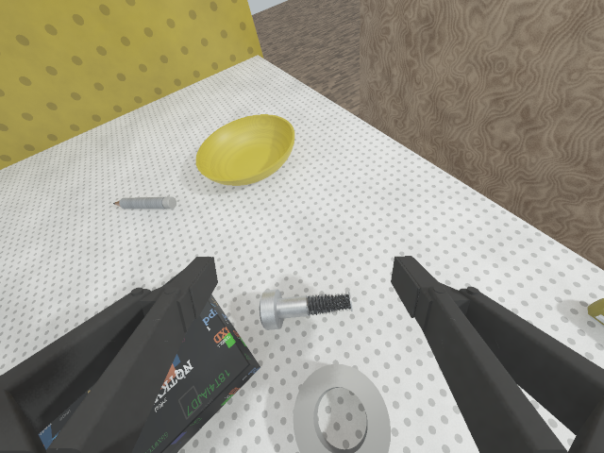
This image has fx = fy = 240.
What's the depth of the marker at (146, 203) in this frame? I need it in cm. 30.2 centimeters
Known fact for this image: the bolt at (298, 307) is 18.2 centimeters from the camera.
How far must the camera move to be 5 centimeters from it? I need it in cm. 13.2 centimeters
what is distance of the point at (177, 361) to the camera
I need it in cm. 17.4 centimeters
